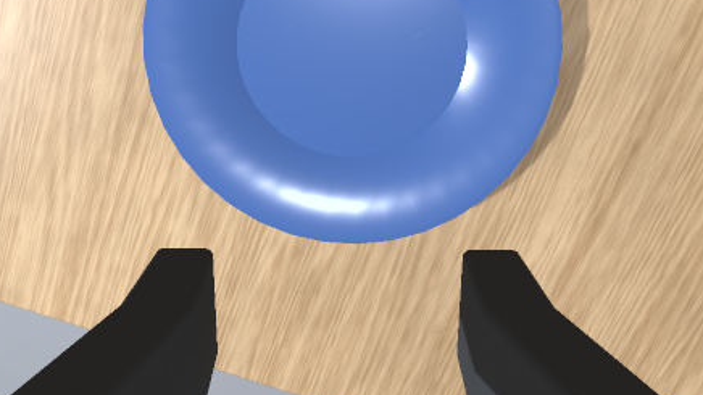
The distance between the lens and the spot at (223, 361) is 456 millimetres.
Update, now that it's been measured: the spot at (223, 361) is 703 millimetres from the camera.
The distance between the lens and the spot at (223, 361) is 703 millimetres.
